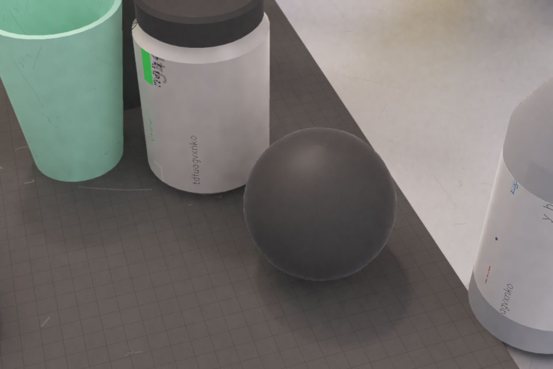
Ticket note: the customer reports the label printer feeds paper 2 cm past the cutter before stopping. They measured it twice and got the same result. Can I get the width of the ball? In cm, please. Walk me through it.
Depth ≈ 34.6 cm
Opposite edges: (243, 204), (396, 204)
Span in pixels = 396 - 243 = 153 px
Focal length ≈ 820 px
True span = depth × span in pixels / focal length = 34.6 × 153 / 820 = 6.5 cm
